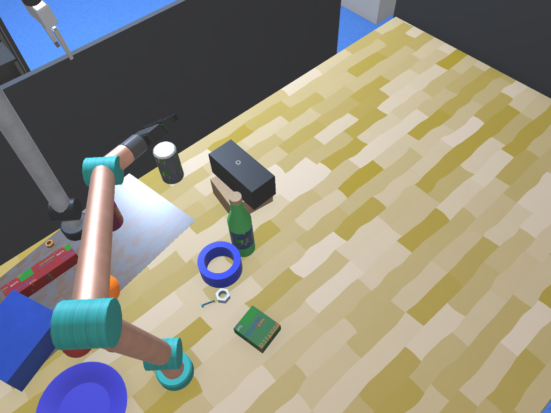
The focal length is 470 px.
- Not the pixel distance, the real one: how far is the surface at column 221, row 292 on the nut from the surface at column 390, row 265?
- 441 mm.
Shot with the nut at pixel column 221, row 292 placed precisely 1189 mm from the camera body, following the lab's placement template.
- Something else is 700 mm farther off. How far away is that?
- 1889 mm.
